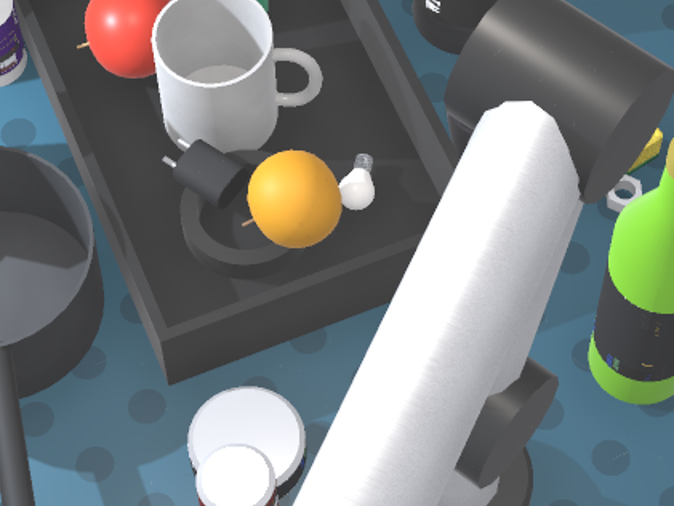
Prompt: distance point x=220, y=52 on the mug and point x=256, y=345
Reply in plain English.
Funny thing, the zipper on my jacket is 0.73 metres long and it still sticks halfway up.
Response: About 0.26 metres, straight-line.

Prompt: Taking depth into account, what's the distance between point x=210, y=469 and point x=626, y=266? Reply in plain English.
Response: My estimate is 0.31 metres.

